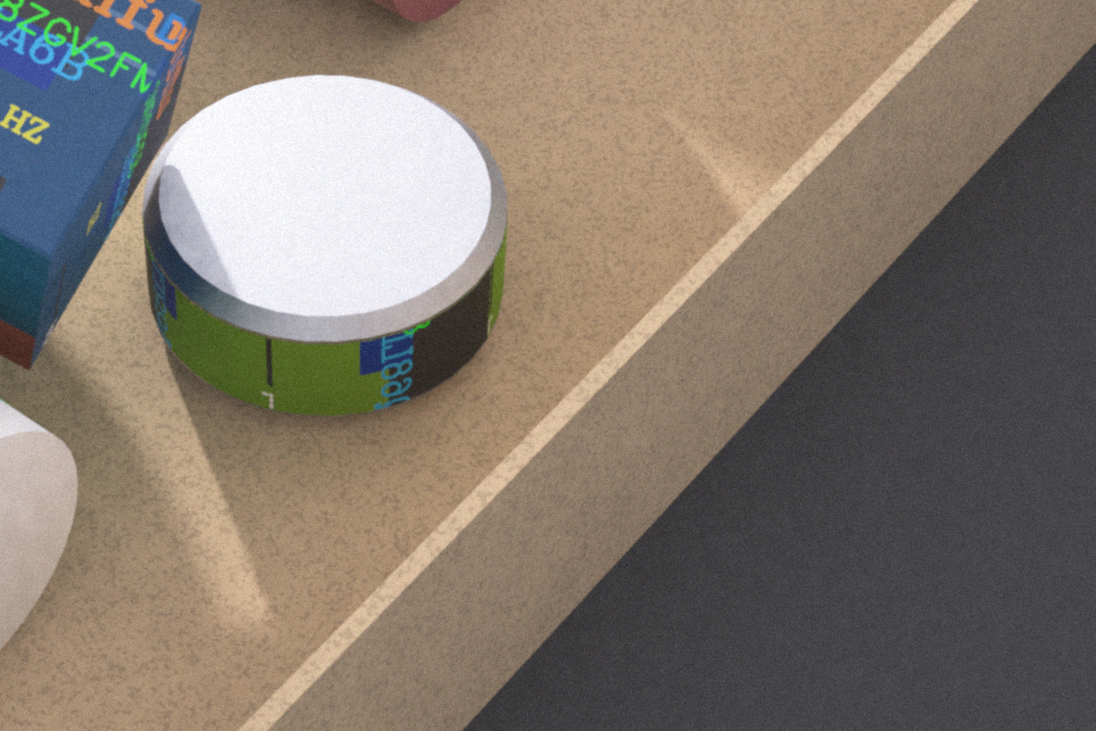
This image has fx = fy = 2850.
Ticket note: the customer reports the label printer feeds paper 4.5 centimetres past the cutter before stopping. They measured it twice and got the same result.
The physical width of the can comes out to 8.2 centimetres.
